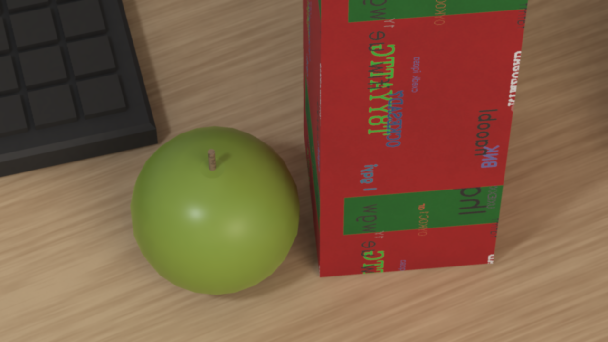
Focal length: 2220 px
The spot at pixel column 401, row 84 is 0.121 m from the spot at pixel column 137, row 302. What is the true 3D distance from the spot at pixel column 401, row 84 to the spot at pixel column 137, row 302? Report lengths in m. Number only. 0.121
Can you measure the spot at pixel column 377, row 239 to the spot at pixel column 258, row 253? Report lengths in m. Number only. 0.037
